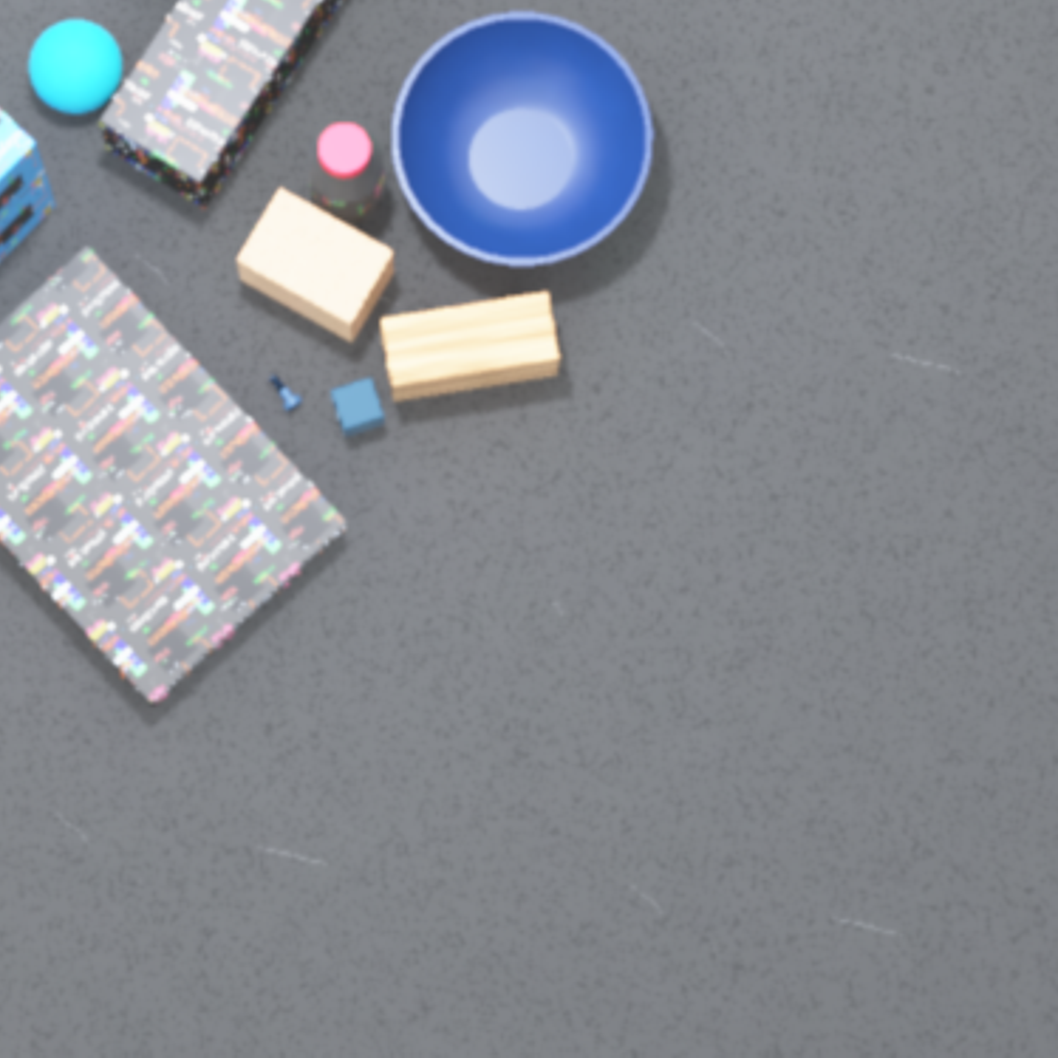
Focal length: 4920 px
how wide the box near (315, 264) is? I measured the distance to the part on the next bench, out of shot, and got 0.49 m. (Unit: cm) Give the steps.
Depth ≈ 297.9 cm
Edge pixels: (291, 308), (338, 224)
Size in pixels = √((338 − 291)² + (308 − 224)²) = 96 px
Actual size = depth × size in pixels / focal length = 297.9 × 96 / 4920 = 5.8 cm
